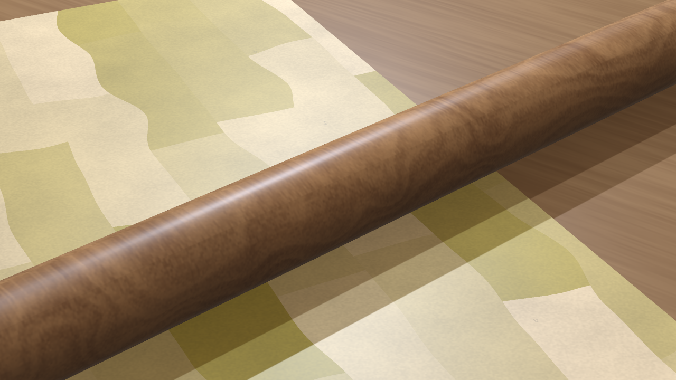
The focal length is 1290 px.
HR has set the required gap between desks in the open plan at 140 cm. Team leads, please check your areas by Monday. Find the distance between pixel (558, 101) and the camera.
approx. 35.4 cm
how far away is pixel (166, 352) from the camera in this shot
approx. 29 cm
